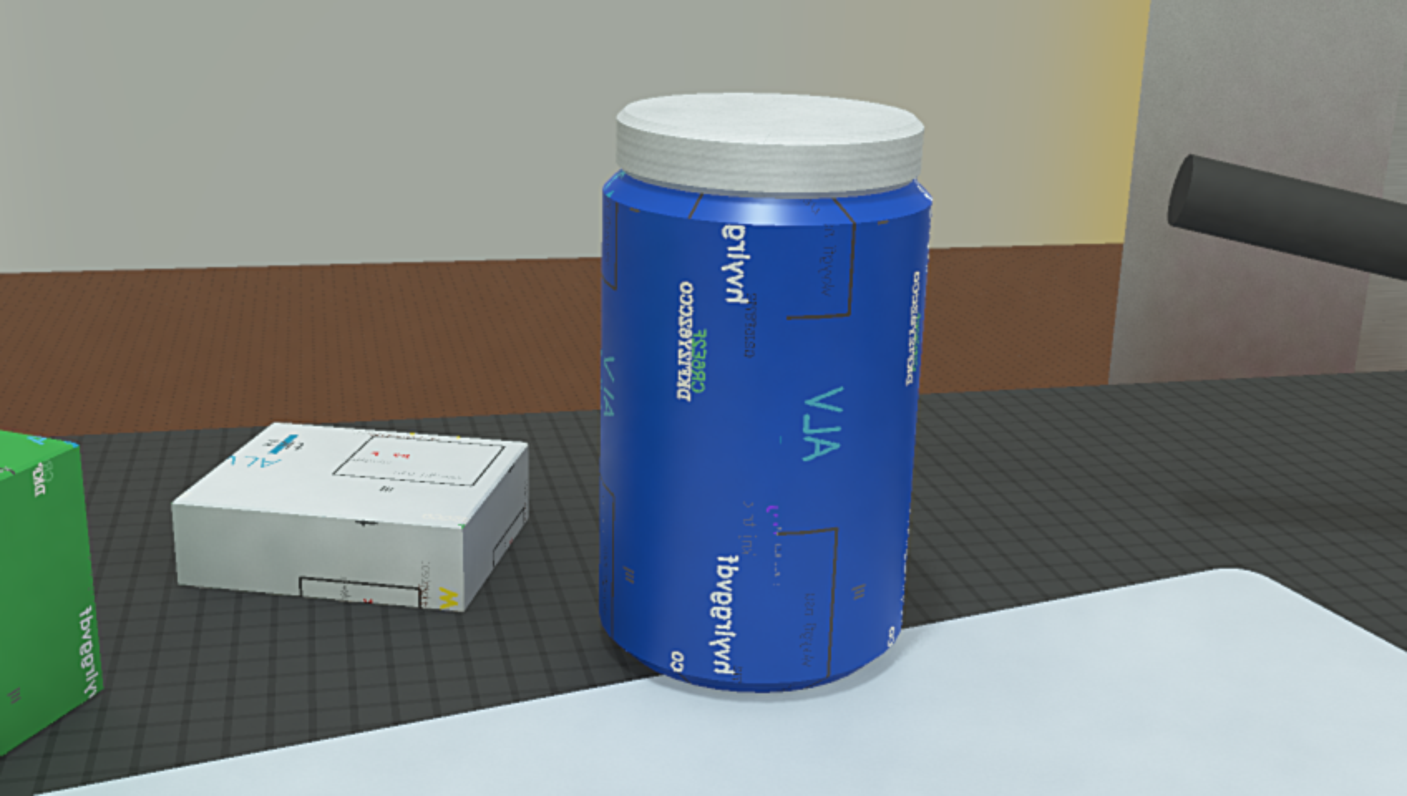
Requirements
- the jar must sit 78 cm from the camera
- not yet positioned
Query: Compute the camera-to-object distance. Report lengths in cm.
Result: 38 cm
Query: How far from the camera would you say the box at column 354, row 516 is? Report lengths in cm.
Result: 45 cm
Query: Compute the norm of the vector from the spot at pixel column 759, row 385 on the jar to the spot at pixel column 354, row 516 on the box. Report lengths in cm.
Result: 14 cm
